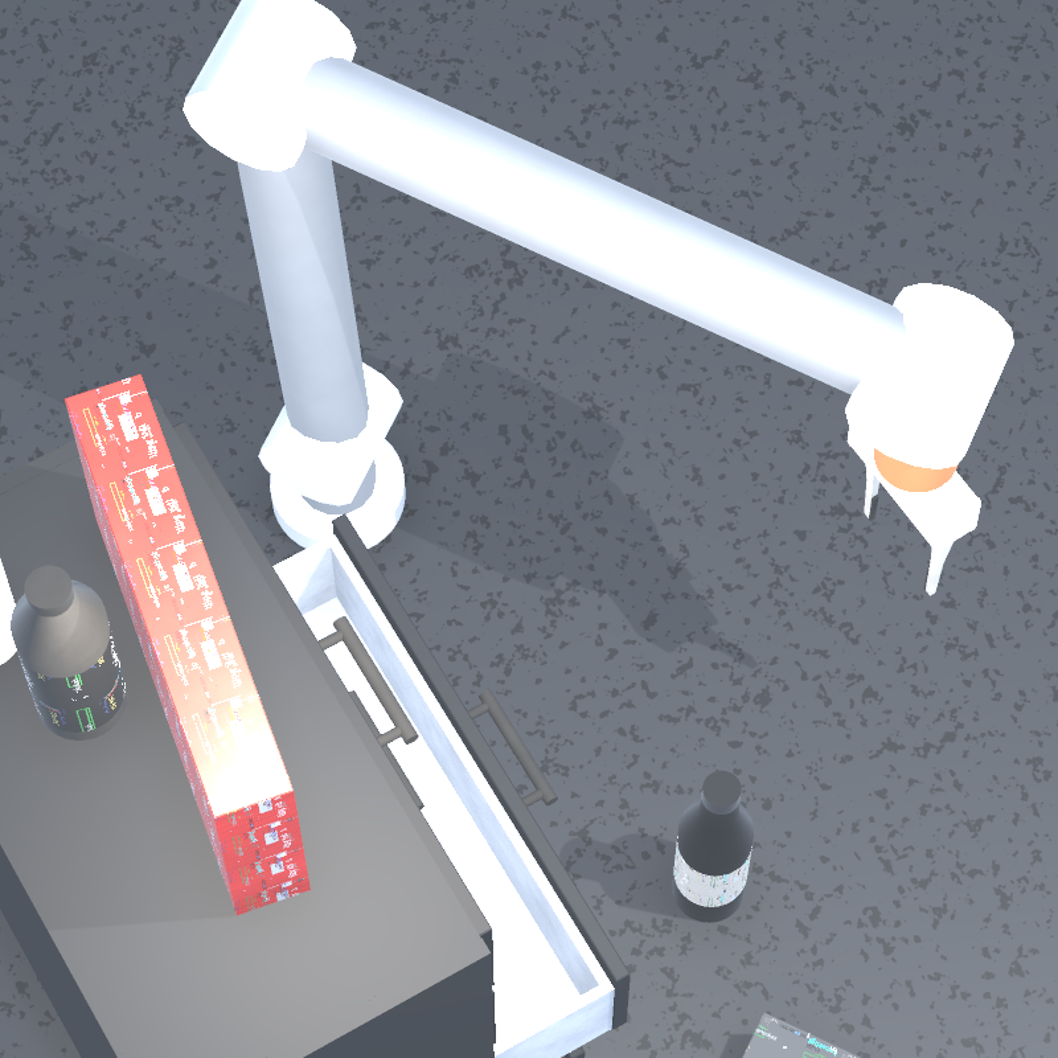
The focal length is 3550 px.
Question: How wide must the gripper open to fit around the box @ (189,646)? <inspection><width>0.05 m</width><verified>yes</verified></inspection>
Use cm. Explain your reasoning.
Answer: Actual span = 5.0 cm (from the question)
Answer: 5.0 cm
